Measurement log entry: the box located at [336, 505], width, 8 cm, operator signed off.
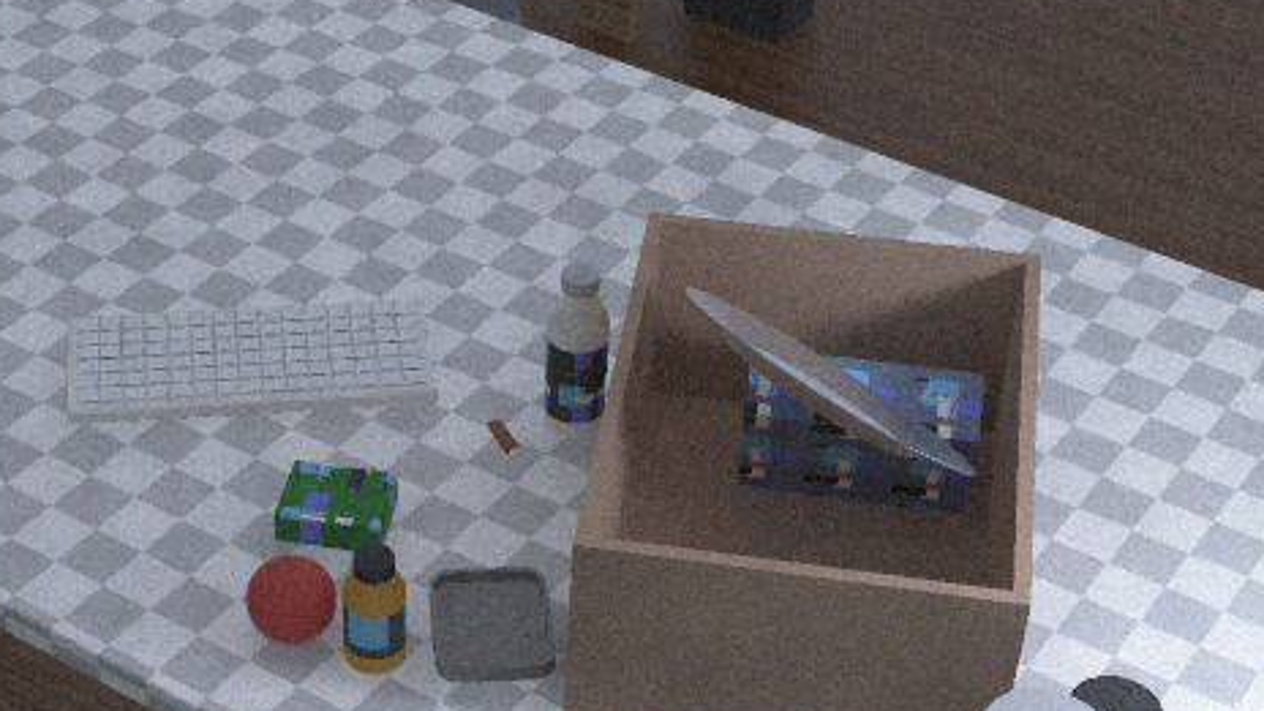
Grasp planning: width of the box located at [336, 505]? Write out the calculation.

True size = 8.0 cm (from the question)
There's nothing to calculate: the width is 8.0 cm.
